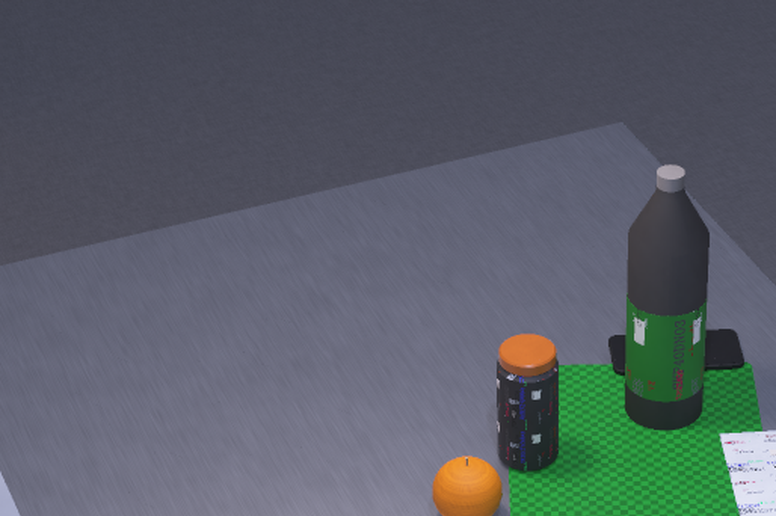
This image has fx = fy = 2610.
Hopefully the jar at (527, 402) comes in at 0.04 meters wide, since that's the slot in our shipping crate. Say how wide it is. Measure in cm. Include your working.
Distance from the camera ≈ 281.7 cm
Edges: (497, 402), (557, 402)
Size in pixels = 557 − 497 = 60 px
Real size = distance from the camera × size in pixels ÷ focal length = 281.7 × 60 ÷ 2610 = 6.5 cm
